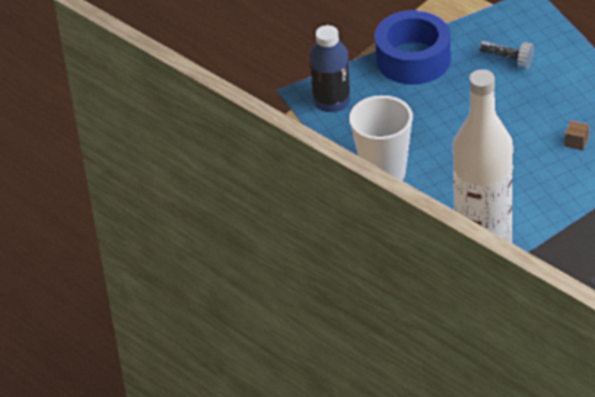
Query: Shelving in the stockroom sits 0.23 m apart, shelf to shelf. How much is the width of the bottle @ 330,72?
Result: about 0.05 m
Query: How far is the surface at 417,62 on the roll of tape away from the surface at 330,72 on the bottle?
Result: about 0.14 m
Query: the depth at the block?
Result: about 2.95 m
